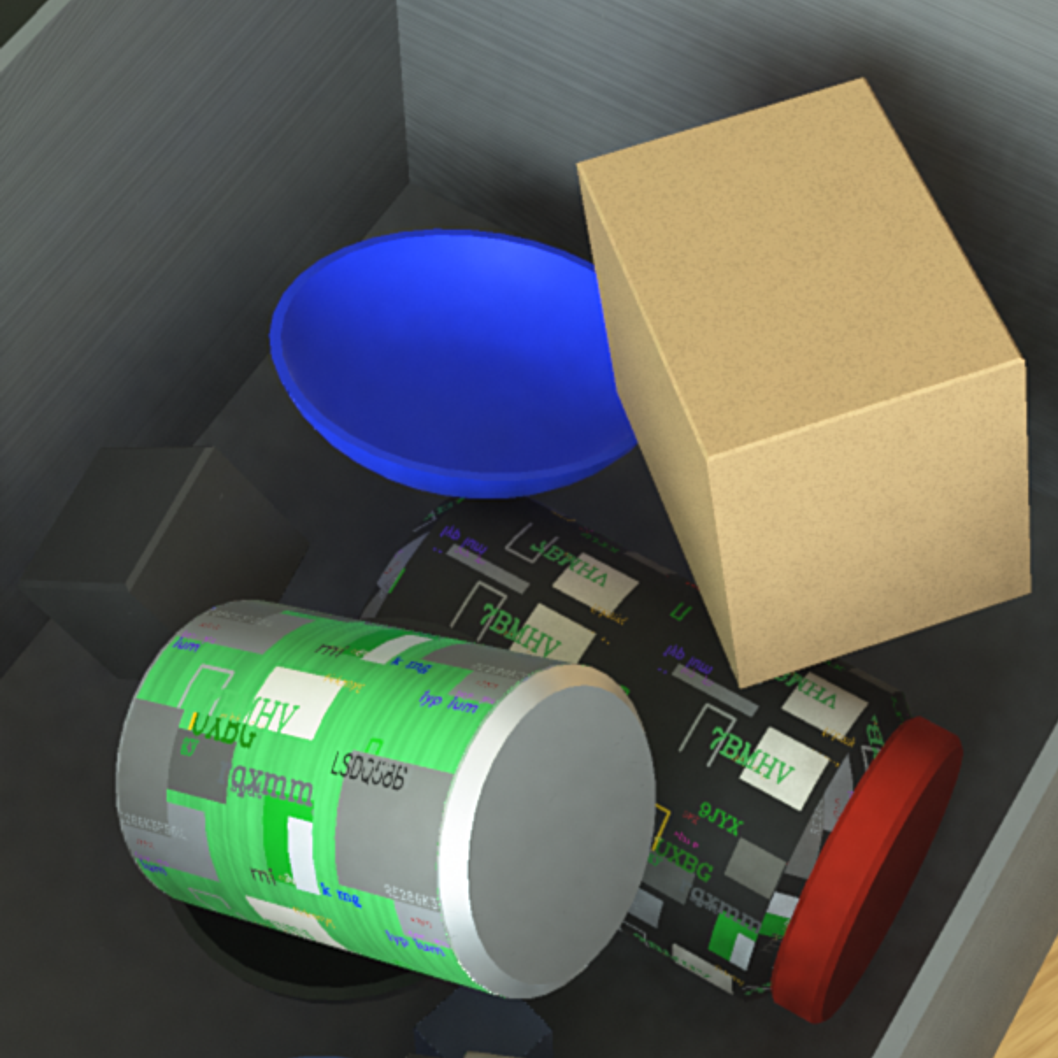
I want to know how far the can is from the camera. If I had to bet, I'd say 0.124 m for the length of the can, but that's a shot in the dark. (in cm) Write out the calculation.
Real span ~ 12.6 cm
Endpoints: (130, 708), (647, 861)
Span in pixels = sqrt((647 - 130)**2 + (861 - 708)**2) = 539 px
Focal length ~ 2850 px
Distance = focal length * real span / span in pixels = 2850 * 12.6 / 539 = 66.6 cm
